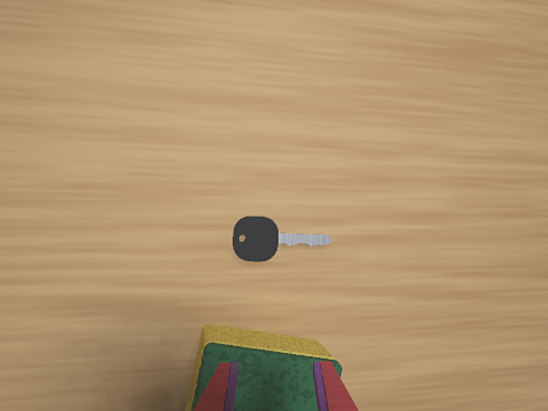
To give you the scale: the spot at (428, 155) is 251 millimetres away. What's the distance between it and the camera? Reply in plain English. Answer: The depth is 251 millimetres.
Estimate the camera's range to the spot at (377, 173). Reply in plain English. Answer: 244 millimetres.
